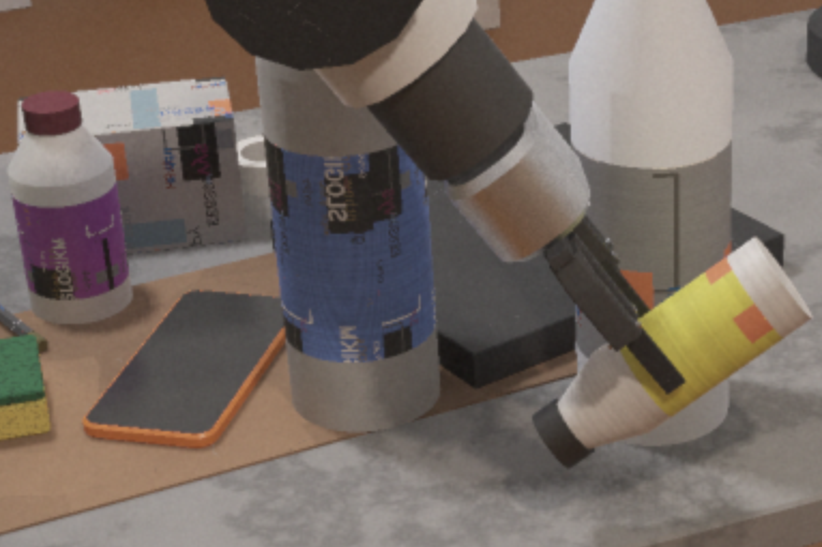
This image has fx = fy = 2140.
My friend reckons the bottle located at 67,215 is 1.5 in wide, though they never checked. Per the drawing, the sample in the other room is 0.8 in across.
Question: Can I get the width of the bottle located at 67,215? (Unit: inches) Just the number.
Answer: 2.1

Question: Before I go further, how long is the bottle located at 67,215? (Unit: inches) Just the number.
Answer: 4.9

